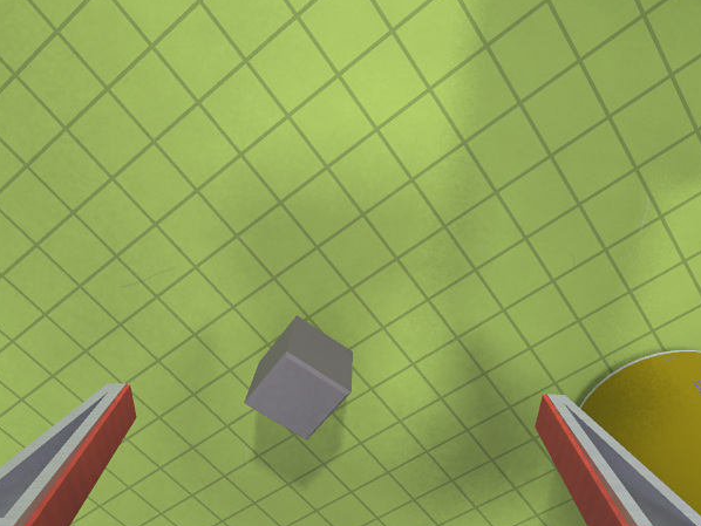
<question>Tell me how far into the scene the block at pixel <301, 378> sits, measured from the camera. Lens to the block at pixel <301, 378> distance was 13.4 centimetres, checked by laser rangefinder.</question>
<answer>13.4 centimetres</answer>
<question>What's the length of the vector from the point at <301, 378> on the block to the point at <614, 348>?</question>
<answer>11 centimetres</answer>
